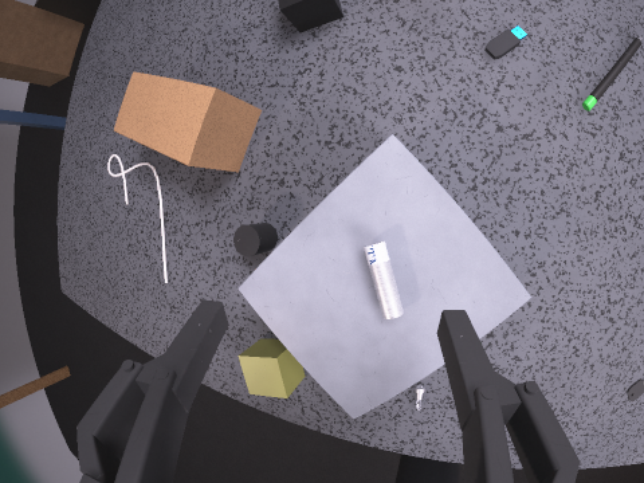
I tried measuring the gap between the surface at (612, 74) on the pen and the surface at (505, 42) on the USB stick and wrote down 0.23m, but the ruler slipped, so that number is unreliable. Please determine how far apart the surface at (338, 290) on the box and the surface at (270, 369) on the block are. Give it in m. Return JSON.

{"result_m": 0.118}

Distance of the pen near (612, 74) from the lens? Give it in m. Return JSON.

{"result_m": 0.161}

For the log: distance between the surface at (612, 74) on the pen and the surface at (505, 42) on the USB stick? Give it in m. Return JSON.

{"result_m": 0.112}

